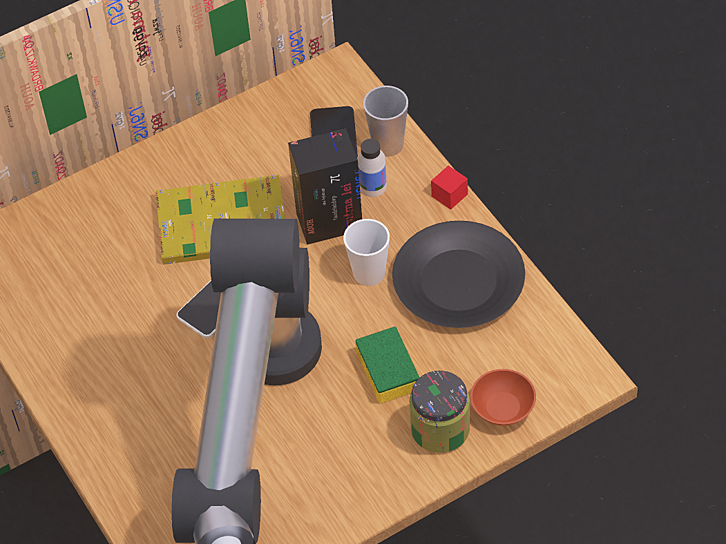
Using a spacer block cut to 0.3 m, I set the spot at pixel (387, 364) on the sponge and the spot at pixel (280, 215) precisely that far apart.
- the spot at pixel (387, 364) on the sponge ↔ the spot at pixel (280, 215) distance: 0.3 m
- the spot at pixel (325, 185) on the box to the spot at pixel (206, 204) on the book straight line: 0.2 m
